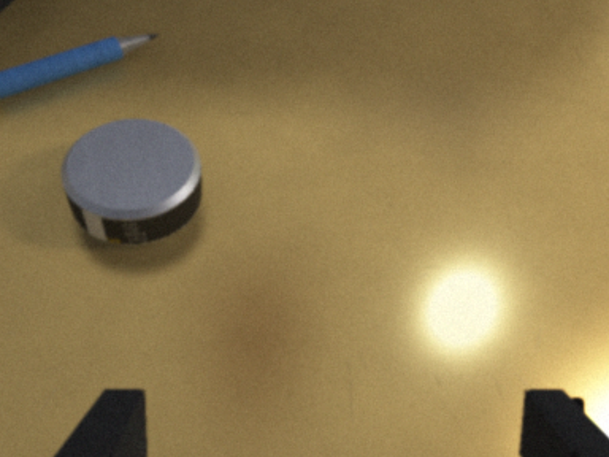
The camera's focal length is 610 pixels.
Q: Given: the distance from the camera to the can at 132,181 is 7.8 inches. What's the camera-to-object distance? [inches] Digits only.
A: 7.8
